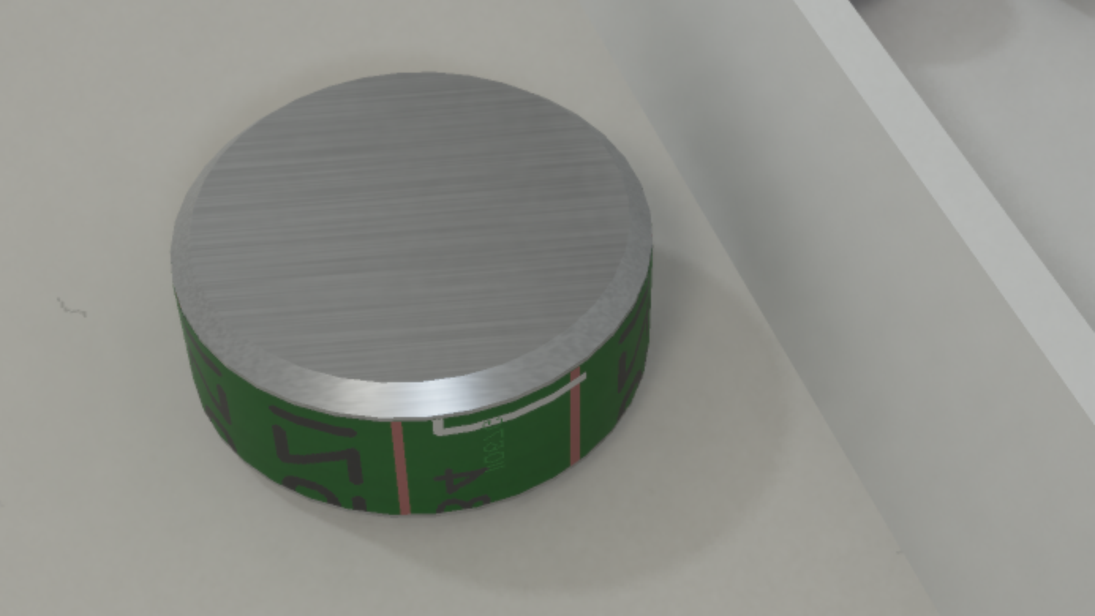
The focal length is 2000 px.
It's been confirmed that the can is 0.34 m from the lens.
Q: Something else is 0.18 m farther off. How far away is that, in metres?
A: 0.52 m
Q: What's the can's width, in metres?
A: 0.08 m
